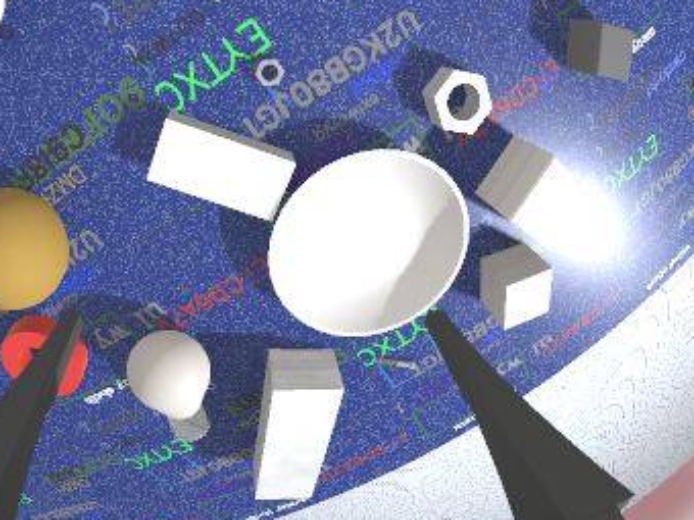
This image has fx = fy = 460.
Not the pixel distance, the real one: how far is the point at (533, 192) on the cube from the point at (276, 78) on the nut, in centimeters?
About 15 cm.
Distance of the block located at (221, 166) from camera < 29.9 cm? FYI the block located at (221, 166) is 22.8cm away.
yes
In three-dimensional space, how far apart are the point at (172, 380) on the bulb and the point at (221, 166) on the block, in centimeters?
Straight line: 12.9 cm.
